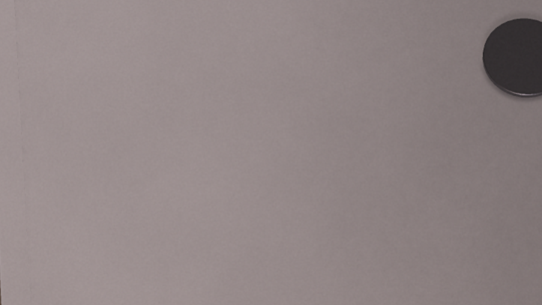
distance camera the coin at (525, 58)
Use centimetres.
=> 64.4cm
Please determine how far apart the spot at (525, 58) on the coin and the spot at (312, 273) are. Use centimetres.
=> 9.2cm
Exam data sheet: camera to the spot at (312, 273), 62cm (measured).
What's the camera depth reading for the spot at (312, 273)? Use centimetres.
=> 62cm
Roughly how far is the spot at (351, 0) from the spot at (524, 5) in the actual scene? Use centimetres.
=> 5.1cm
